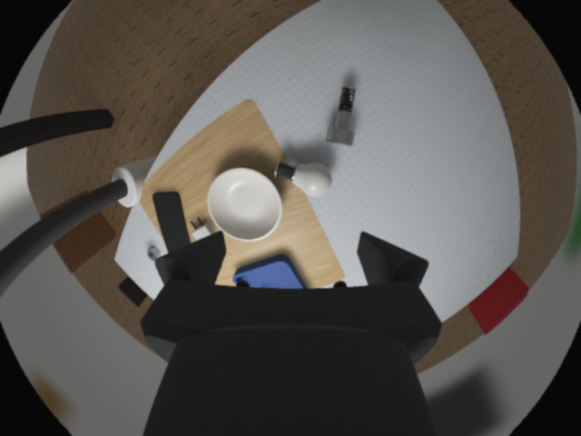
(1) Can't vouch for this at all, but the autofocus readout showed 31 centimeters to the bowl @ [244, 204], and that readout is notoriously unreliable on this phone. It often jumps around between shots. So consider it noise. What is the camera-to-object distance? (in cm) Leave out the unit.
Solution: 30.2
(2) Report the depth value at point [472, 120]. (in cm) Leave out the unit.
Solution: 20.3
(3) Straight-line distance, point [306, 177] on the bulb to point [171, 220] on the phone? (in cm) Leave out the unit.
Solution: 27.1
